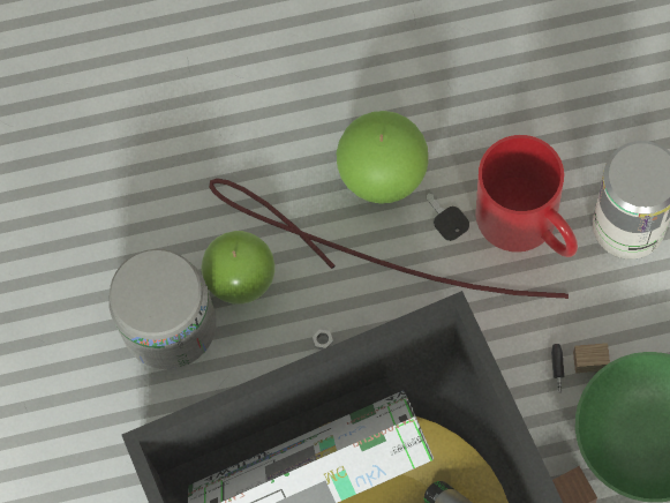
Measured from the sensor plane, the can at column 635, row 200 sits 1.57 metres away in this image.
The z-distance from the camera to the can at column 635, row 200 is 1.57 metres.
